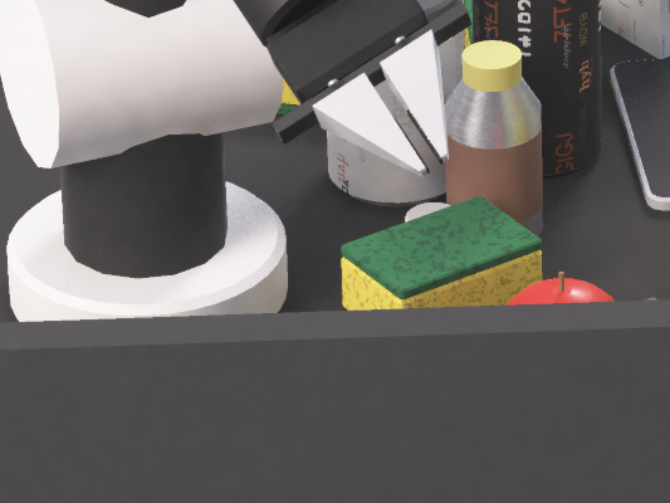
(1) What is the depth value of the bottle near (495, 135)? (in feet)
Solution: approximately 10.3 feet
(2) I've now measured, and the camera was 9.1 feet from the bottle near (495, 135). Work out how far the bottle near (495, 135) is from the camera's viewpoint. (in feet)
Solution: 9.1 feet
